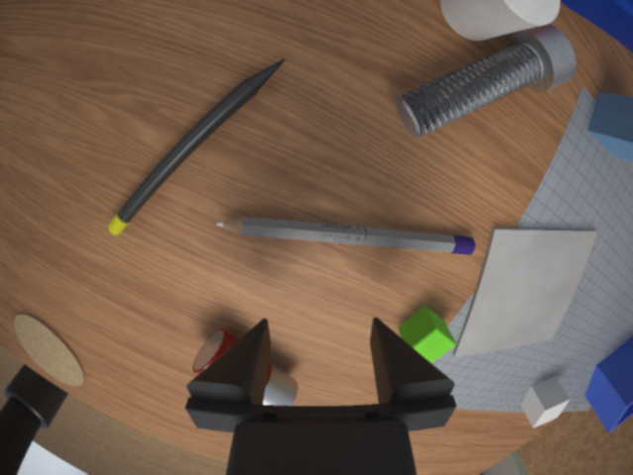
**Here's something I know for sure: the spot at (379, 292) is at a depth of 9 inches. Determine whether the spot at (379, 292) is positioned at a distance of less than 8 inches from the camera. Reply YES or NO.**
NO.

